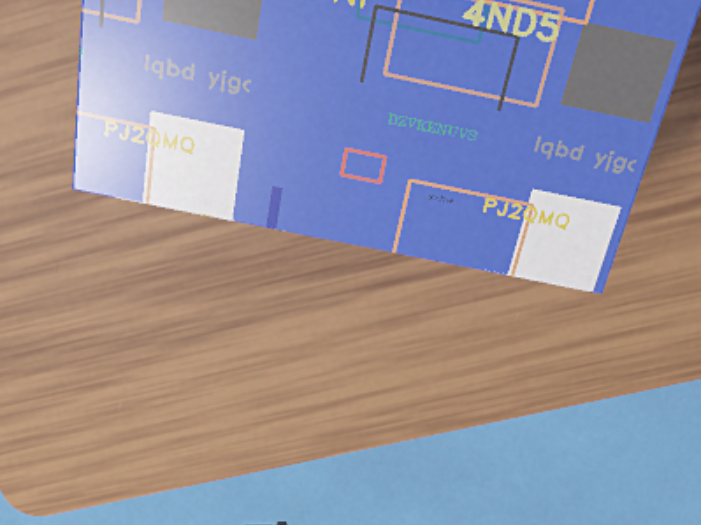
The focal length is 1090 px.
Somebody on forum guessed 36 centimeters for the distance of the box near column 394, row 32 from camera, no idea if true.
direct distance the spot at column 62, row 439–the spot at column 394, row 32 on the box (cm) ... 23
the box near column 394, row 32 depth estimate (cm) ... 28
